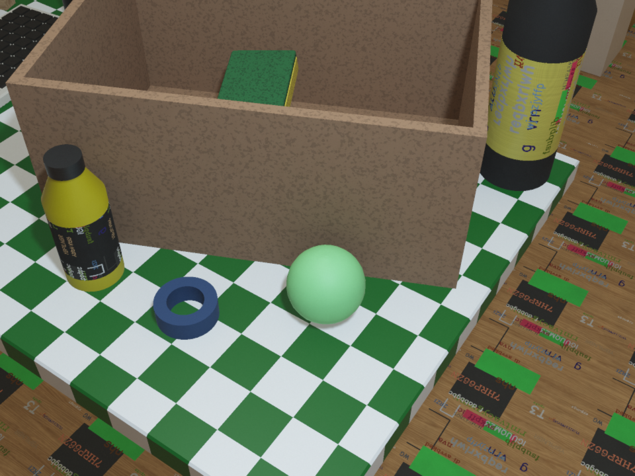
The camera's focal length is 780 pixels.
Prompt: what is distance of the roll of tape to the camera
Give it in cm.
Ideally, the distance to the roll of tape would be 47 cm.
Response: 64 cm

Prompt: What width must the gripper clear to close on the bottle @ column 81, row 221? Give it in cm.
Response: 5 cm

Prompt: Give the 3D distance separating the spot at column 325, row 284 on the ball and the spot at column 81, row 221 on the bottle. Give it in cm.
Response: 20.5 cm

